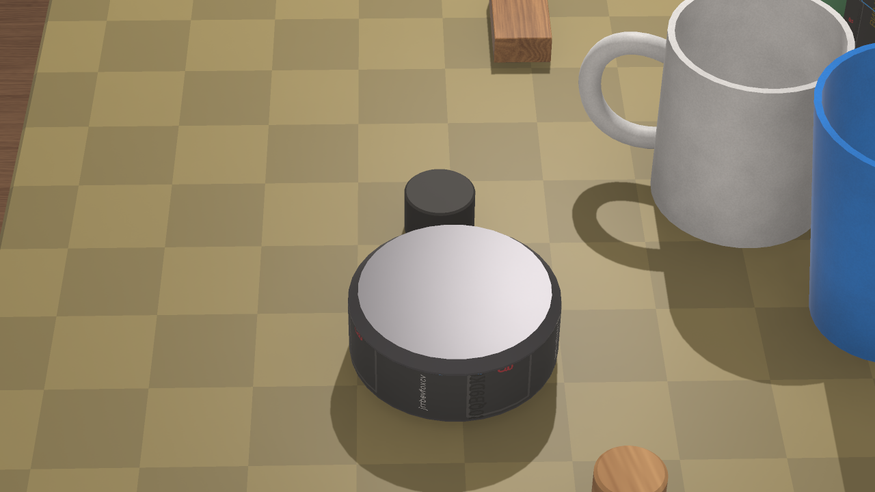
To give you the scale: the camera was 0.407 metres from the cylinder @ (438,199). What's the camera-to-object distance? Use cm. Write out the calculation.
Distance = 40.7 cm (given)
So the depth is 40.7 cm.
